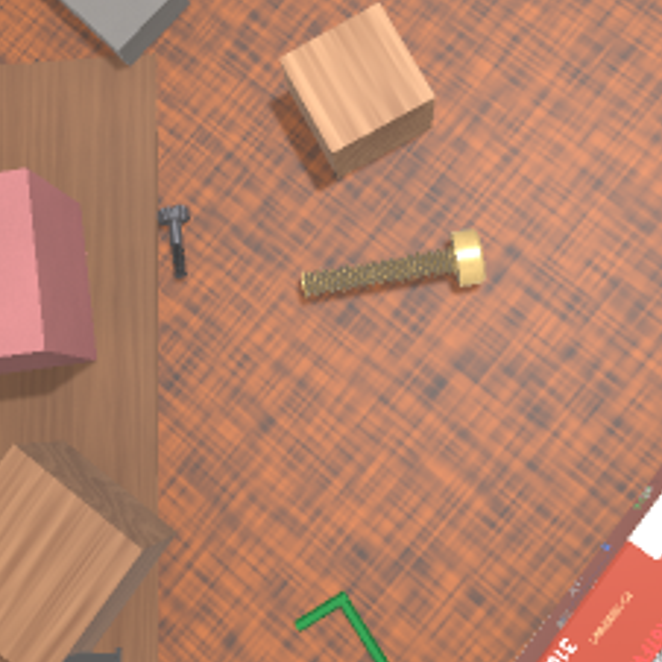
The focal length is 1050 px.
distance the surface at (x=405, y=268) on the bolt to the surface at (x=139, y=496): 4 inches
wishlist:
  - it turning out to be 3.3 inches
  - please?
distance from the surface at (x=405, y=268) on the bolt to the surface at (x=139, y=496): 4 inches
